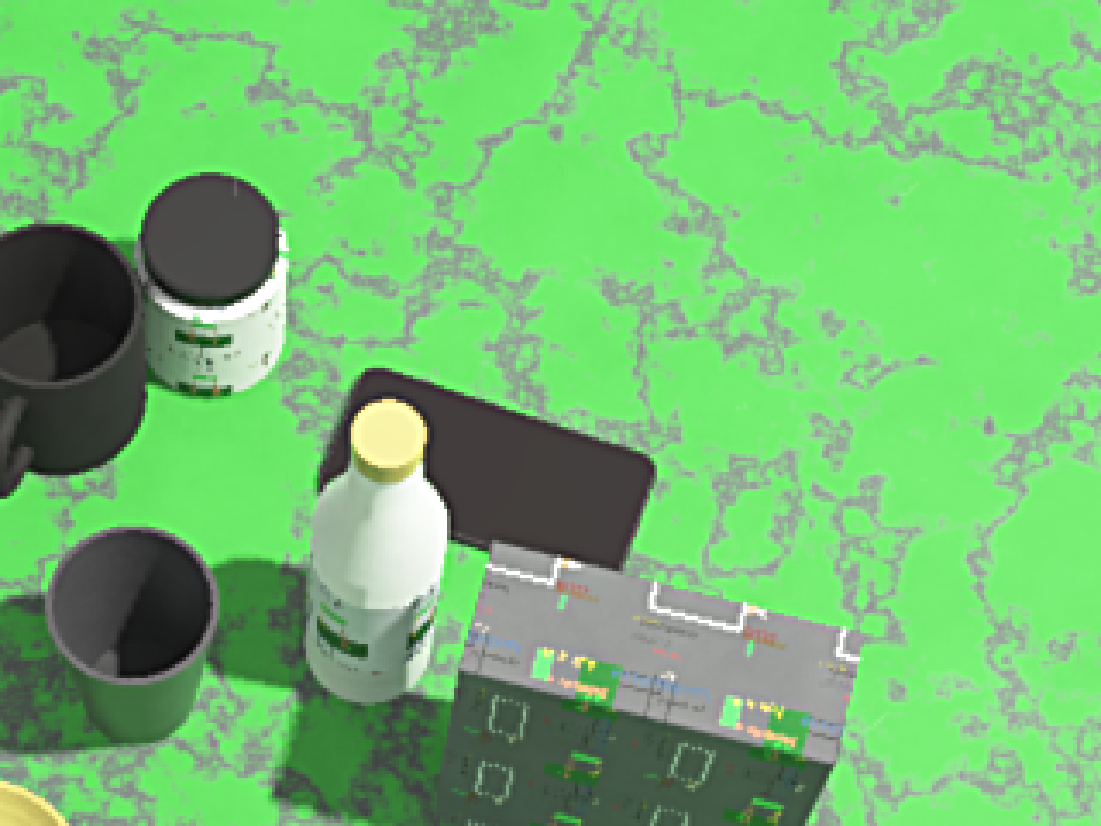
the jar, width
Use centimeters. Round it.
~7 cm
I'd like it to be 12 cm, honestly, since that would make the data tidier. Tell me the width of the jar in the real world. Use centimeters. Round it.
~7 cm
